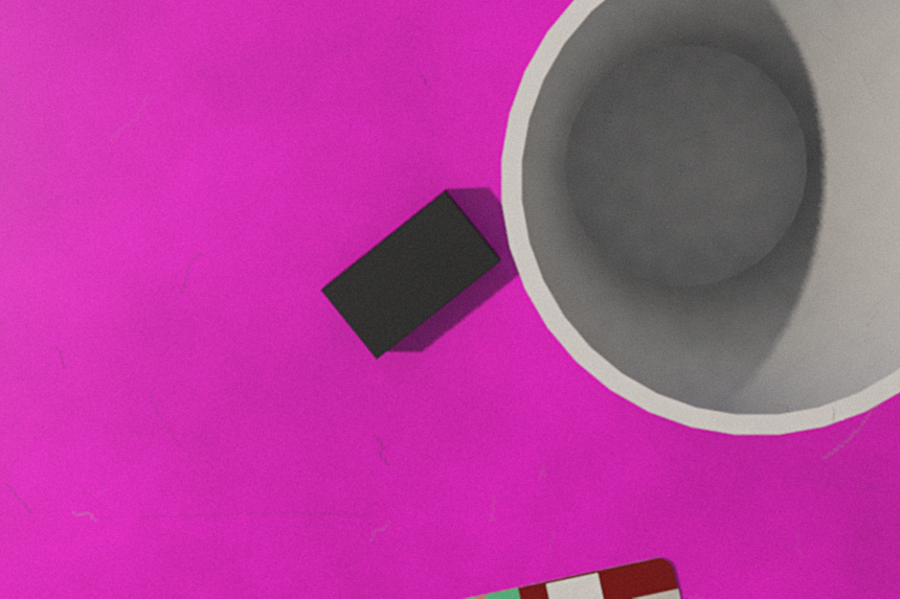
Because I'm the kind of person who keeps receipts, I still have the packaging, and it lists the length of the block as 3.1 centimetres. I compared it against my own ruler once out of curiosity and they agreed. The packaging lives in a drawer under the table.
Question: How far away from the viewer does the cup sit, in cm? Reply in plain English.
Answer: The cup is at a depth of 34.5 centimetres.

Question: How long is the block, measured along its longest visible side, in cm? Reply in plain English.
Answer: The overall length of the block works out to 3.1 centimetres.

